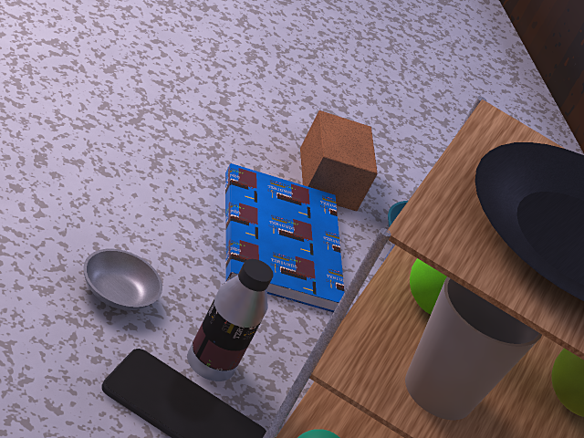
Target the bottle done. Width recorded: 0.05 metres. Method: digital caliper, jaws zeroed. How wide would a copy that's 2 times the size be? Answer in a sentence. Going by the figure you gave, it's 0.1 metres.
